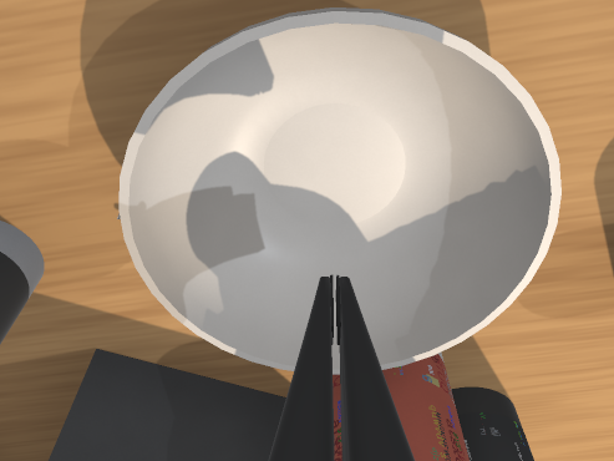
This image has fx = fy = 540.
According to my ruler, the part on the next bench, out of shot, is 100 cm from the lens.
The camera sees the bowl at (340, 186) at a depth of 20.7 cm.
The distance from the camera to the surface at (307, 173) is 20.4 cm.
